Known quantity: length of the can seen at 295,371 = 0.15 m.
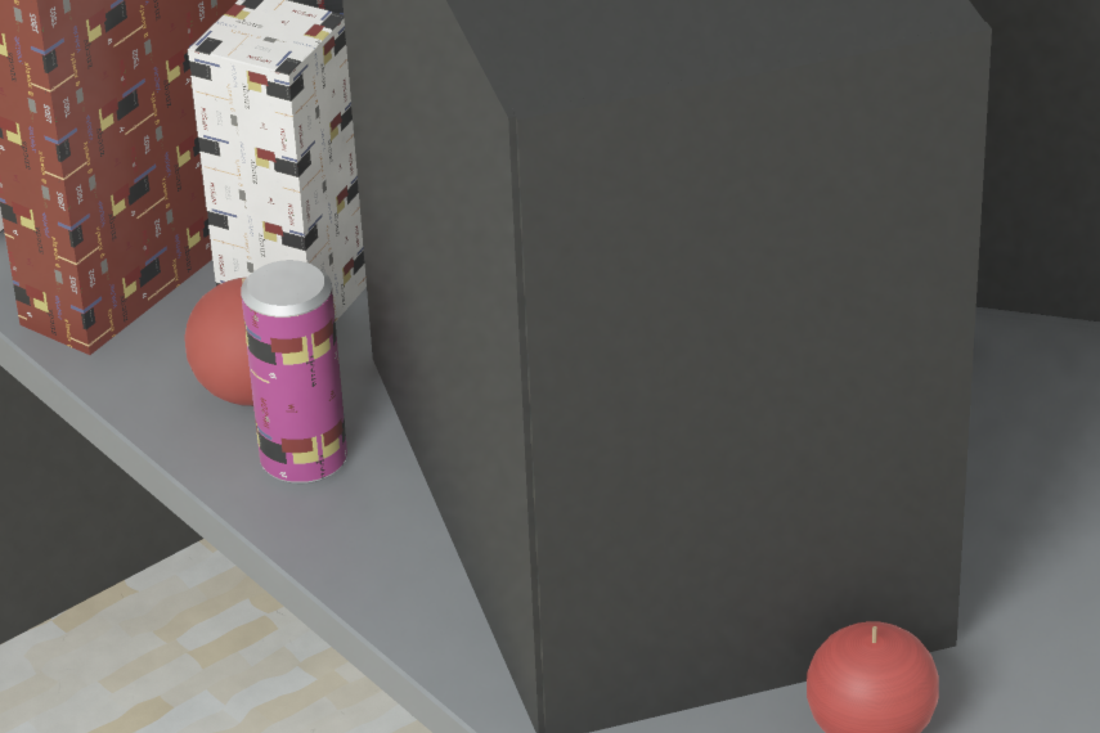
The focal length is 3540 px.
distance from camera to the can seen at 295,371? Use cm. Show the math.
Real size ≈ 15.0 cm, as given
Edges: (283, 260), (308, 482)
Size in pixels = √((308 − 283)² + (482 − 260)²) = 223 px
Distance = focal length × real size / size in pixels = 3540 × 15.0 / 223 = 238.1 cm
